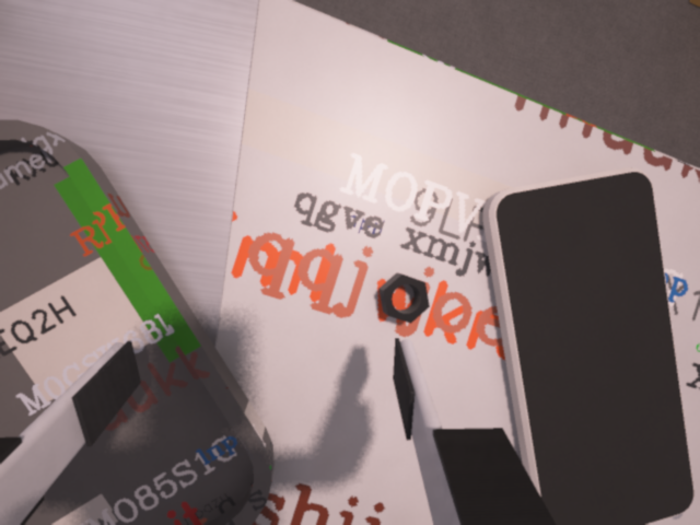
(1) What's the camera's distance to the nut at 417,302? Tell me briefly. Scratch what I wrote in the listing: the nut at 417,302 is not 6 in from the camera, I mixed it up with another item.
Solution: 5 in.
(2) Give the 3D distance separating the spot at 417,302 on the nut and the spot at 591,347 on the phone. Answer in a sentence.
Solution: I'd say 3 in.
